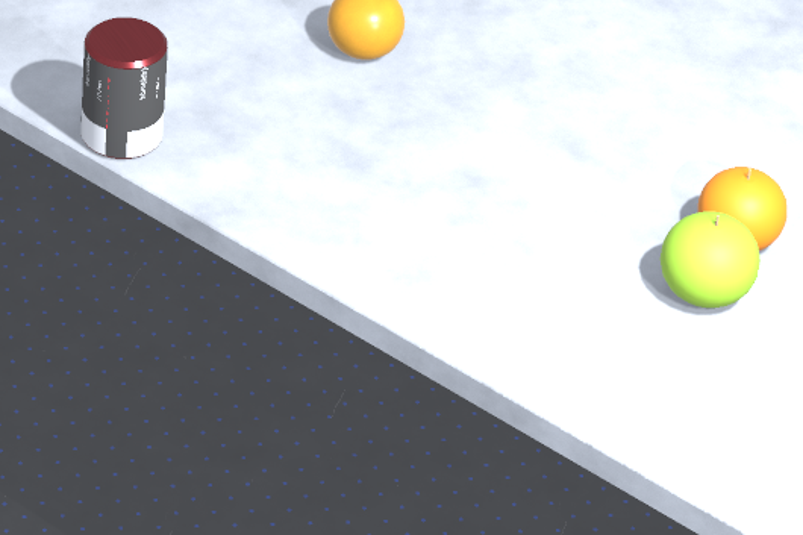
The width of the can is 0.07m.
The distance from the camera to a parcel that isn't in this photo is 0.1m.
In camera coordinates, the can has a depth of 3.04m.
